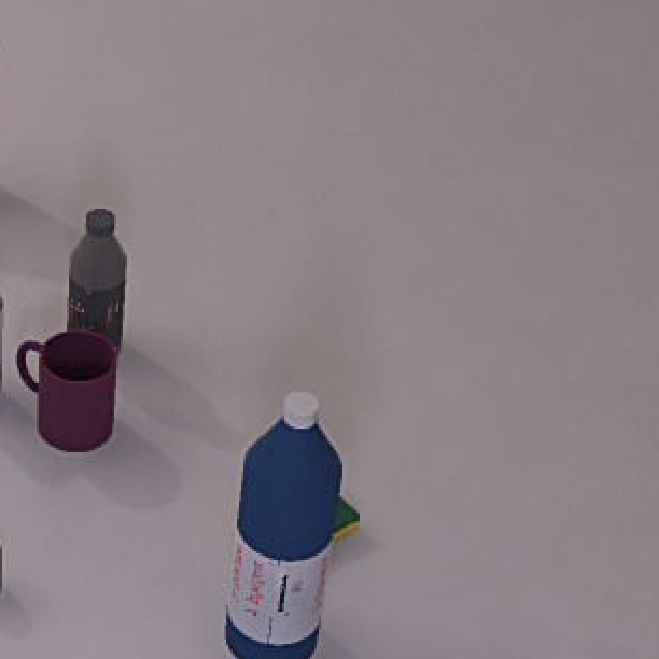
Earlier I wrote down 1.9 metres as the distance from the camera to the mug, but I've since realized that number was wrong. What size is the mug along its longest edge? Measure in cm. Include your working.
Depth ≈ 258.9 cm
Edges: (67, 332), (67, 451)
Size in the image = 451 − 332 = 119 px
Focal length ≈ 2550 px
Actual size = depth × size in the image ÷ focal length = 258.9 × 119 ÷ 2550 = 12.1 cm
